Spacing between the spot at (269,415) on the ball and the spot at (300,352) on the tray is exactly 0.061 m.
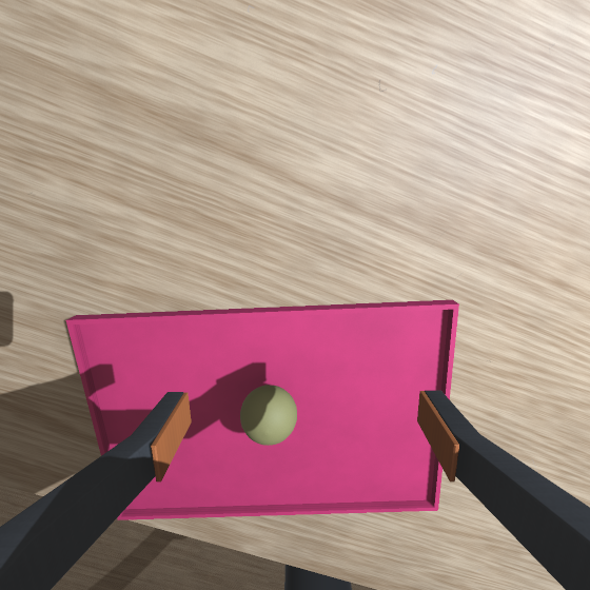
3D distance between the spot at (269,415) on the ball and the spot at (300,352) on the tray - 0.061 m
